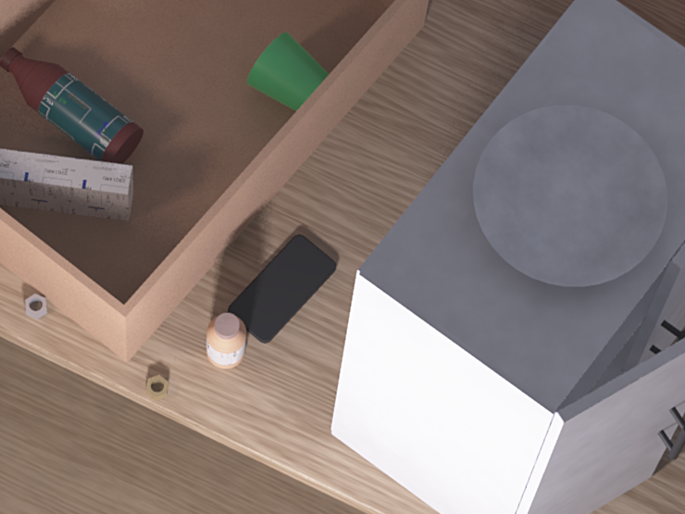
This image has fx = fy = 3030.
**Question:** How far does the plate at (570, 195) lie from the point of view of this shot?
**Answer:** ~10.7ft

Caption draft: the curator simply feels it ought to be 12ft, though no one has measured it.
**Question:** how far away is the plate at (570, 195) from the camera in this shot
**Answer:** ~10.7ft

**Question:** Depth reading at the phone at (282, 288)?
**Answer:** ~12.5ft

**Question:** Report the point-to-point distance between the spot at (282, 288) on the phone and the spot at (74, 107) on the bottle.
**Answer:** ~1.1ft

